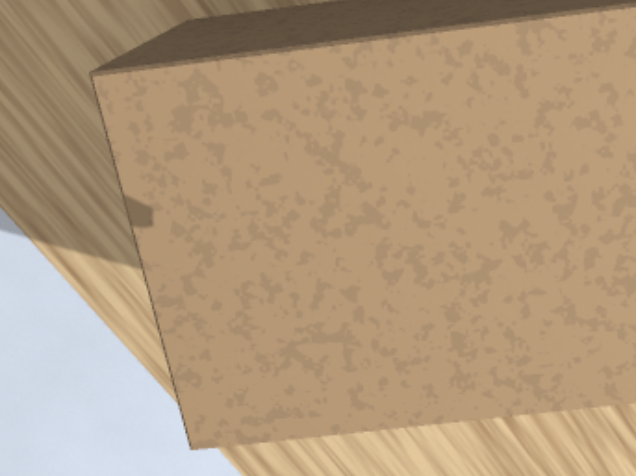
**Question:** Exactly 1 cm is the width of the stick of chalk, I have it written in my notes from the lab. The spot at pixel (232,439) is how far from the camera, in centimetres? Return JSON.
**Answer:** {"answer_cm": 18.7}

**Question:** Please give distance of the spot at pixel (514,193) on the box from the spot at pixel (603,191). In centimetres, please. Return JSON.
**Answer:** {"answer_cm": 1.8}

